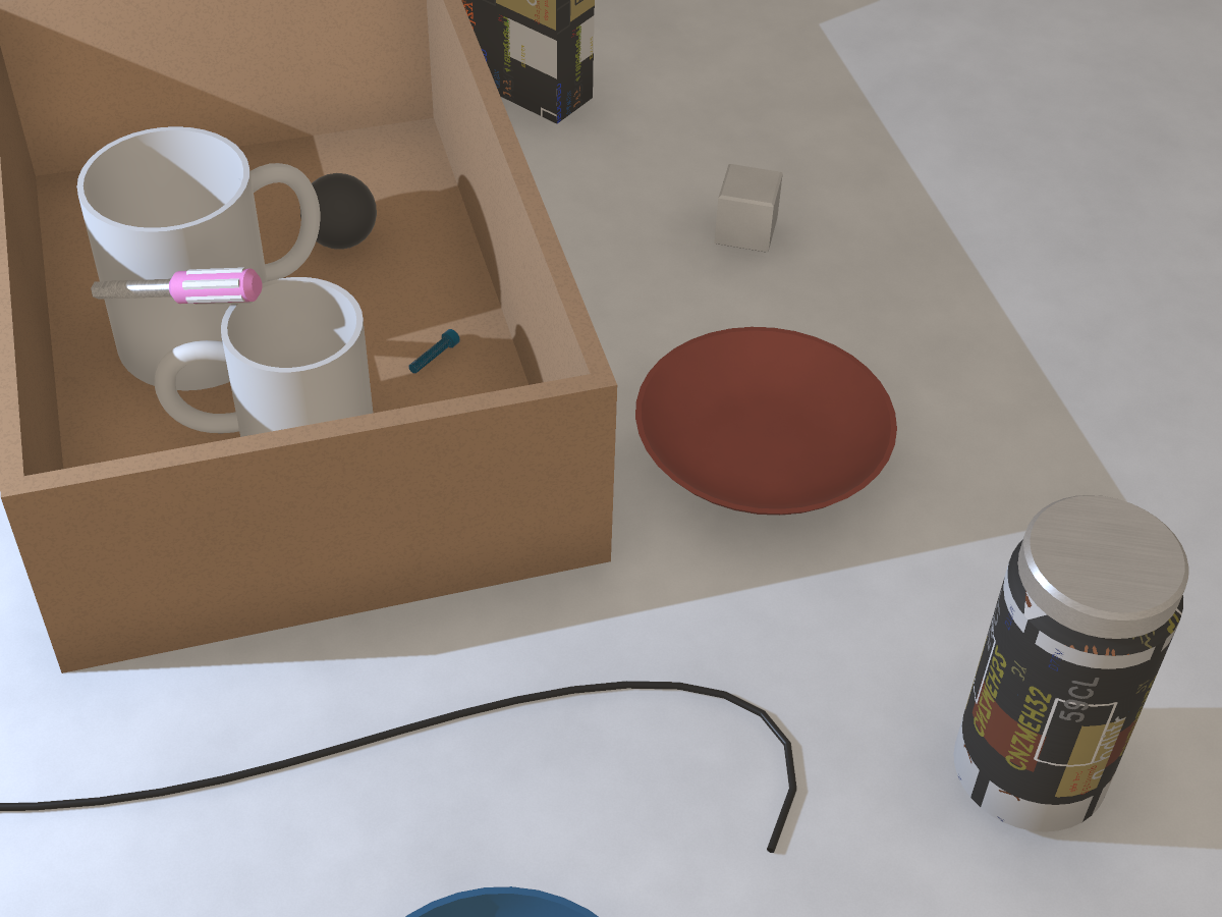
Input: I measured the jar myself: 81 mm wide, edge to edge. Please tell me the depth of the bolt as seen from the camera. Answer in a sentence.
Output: The camera is 1160 mm from the bolt.
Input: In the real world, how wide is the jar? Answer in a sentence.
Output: I'll go with the given 81 mm.
